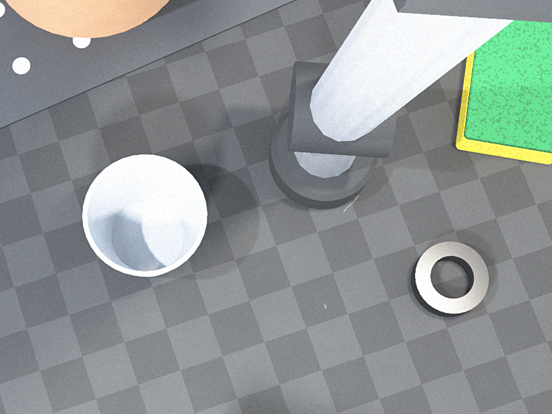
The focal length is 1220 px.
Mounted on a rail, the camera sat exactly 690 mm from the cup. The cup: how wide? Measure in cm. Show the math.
Distance = 69.0 cm (your figure)
Endpoints: (89, 243), (199, 188)
Size in the image = sqrt((199 - 89)^2 + (243 - 188)^2) = 123 px
Physical size = distance * size in the image / focal length = 69.0 * 123 / 1220 = 7.0 cm
